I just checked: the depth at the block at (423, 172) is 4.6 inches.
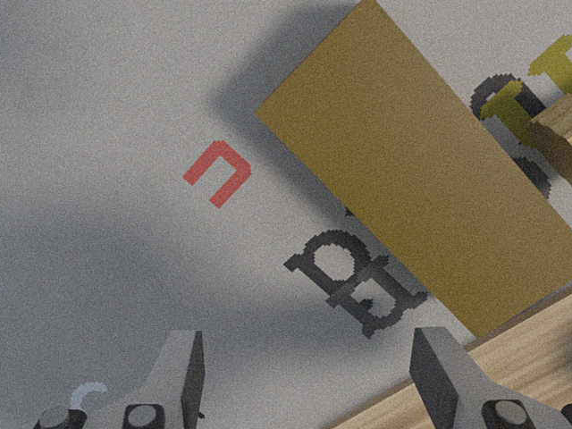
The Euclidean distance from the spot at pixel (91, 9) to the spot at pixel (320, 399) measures 6.4 inches.
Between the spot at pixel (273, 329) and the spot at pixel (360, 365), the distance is 1.5 inches.
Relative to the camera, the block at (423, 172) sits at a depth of 4.6 inches.
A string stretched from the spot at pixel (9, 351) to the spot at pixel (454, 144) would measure 7.4 inches.
